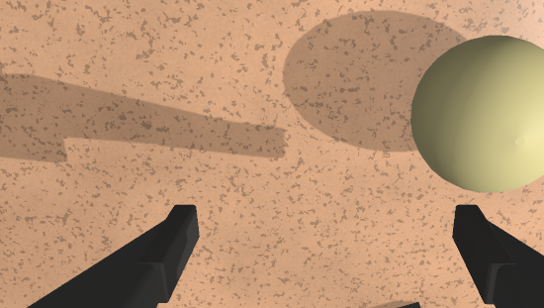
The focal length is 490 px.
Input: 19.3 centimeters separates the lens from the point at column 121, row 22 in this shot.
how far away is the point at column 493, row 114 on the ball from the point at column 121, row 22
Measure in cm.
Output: 13.8 centimeters.
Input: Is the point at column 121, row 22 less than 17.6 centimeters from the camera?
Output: No.
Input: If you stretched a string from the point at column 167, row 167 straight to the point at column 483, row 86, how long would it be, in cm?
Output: 13.1 centimeters.
